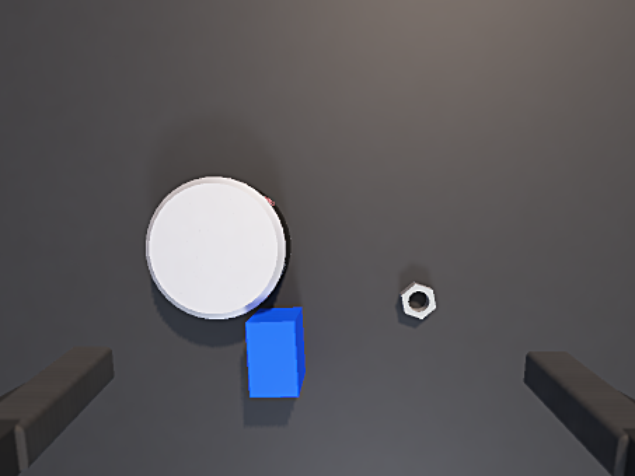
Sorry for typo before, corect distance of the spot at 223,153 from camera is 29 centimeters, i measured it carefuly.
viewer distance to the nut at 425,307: 28 centimeters.
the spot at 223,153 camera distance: 29 centimeters.
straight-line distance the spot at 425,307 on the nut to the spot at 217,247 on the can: 13 centimeters.
